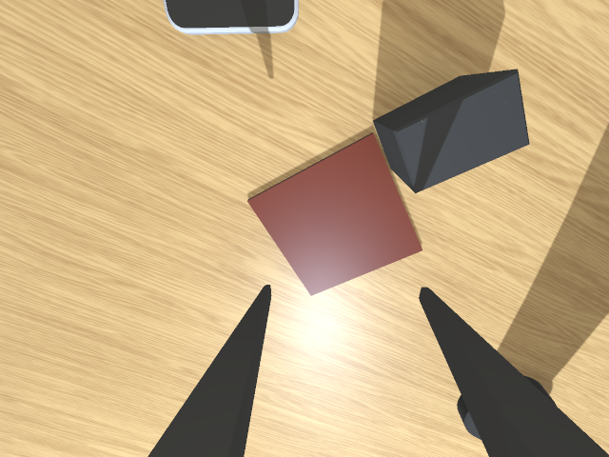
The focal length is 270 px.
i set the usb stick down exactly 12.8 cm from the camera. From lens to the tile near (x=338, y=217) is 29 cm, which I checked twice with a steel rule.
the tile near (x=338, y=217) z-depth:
29 cm
